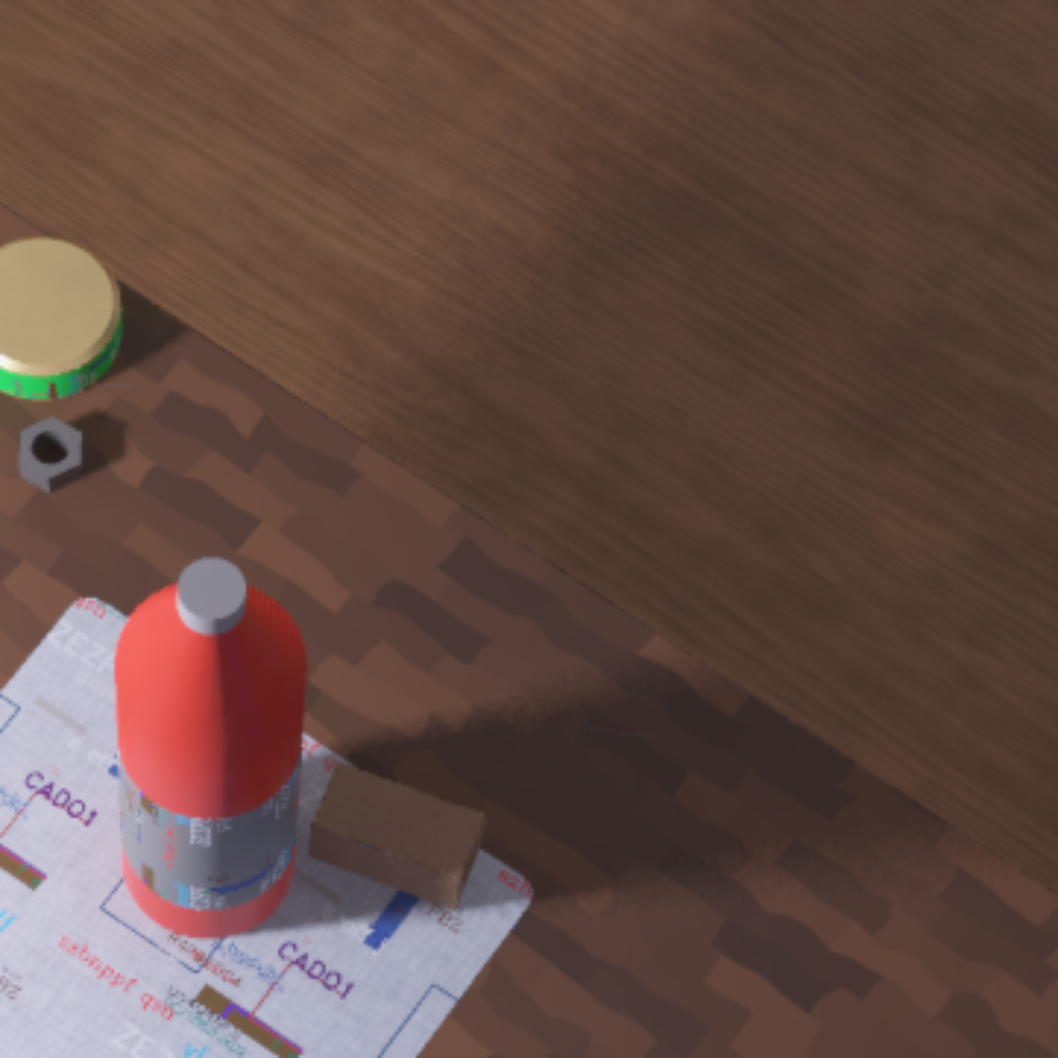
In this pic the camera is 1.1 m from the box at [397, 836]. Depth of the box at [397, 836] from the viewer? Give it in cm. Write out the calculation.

Distance ~ 110.0 cm (as stated)
There's nothing to calculate: the depth is 110.0 cm.
